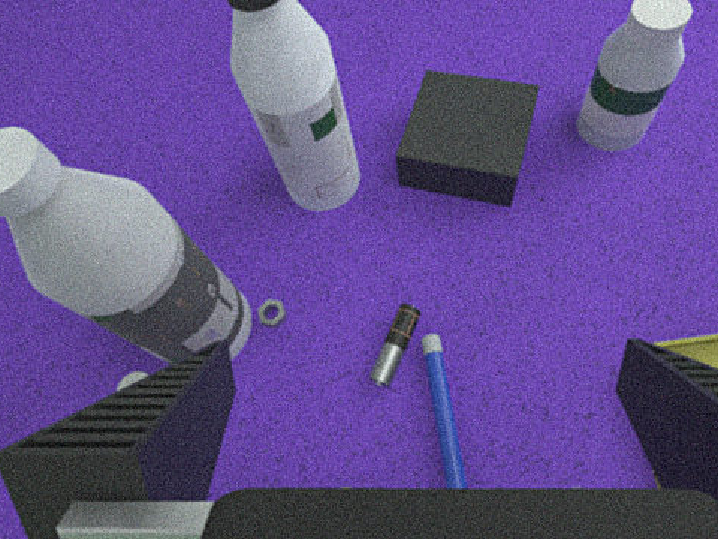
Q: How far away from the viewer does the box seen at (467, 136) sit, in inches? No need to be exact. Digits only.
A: 13
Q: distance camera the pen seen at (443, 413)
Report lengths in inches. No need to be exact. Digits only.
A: 11
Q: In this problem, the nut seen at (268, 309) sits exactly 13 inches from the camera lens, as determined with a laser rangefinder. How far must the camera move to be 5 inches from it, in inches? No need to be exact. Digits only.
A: 8
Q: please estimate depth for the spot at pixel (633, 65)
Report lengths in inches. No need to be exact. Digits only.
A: 11
